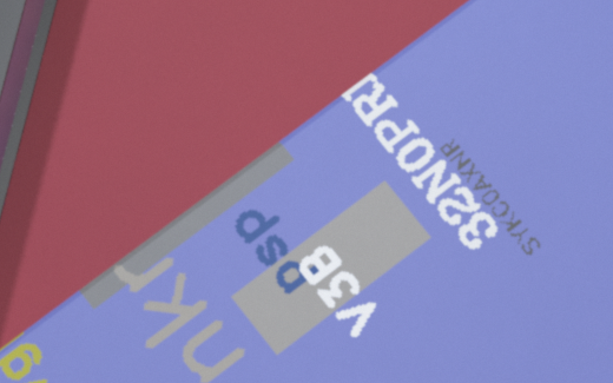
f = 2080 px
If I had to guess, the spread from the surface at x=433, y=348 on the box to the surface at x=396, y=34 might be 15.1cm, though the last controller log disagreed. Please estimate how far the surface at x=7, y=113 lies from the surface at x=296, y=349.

Roughly 9.5cm

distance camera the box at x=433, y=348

Roughly 27.4cm

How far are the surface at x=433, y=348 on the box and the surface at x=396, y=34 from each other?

Roughly 10.1cm

